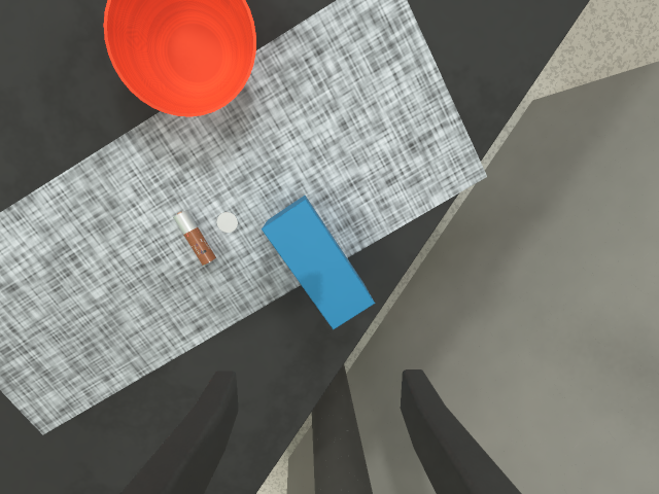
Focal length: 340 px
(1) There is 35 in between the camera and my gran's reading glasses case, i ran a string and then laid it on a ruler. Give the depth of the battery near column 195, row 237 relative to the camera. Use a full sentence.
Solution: The camera depth at the battery near column 195, row 237 is 15.4 in.
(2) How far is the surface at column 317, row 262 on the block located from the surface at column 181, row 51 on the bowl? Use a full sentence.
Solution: A string stretched from the surface at column 317, row 262 on the block to the surface at column 181, row 51 on the bowl would measure 10.5 in.
